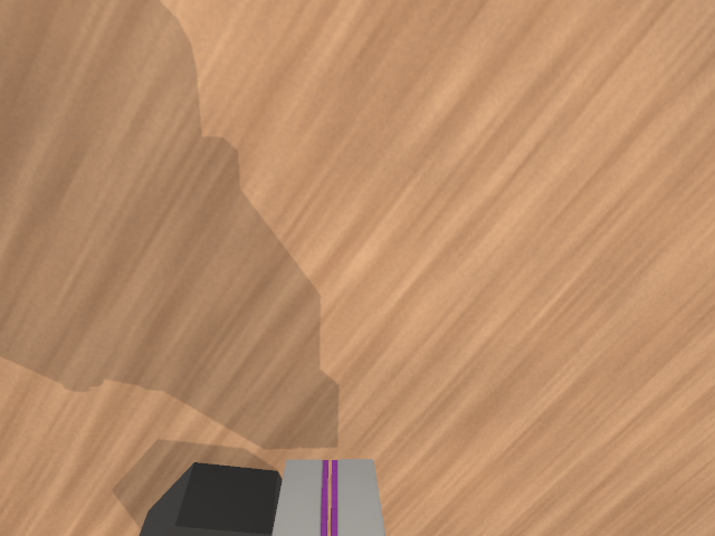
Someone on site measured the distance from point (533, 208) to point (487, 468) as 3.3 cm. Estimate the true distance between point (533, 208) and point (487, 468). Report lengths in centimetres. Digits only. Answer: 3.3
